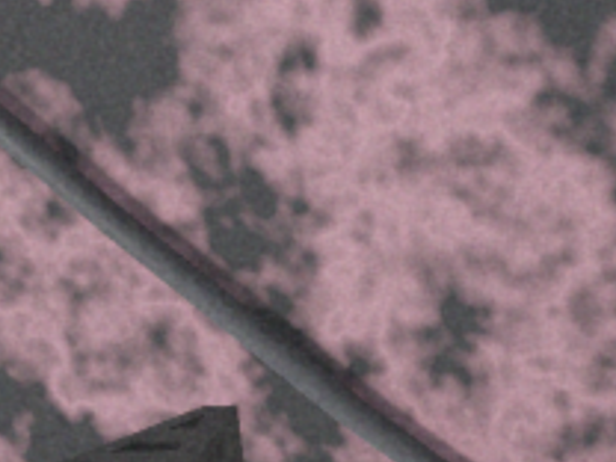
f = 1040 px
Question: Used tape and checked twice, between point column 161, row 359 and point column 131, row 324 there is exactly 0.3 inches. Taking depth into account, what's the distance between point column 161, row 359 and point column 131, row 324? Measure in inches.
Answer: 0.3 inches

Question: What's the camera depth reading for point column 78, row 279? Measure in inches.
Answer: about 7.3 inches

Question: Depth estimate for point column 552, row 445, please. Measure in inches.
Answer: about 6.2 inches

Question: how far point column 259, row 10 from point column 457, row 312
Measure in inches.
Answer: about 2.1 inches

